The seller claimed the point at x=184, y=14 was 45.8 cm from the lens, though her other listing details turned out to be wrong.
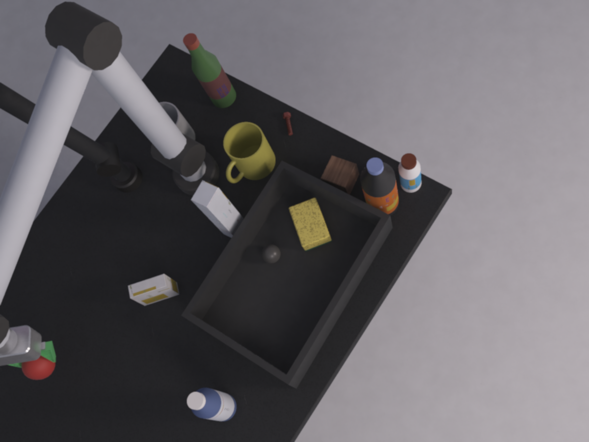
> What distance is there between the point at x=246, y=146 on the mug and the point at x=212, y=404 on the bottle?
Between the point at x=246, y=146 on the mug and the point at x=212, y=404 on the bottle, the distance is 58.2 cm.
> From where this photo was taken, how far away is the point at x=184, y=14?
In camera coordinates, the point at x=184, y=14 has a depth of 256.2 cm.
